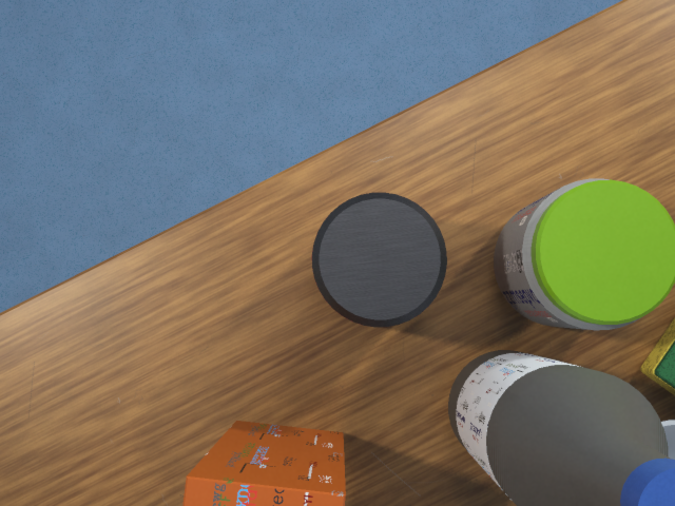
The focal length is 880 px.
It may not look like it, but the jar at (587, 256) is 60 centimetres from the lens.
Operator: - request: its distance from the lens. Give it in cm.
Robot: 60
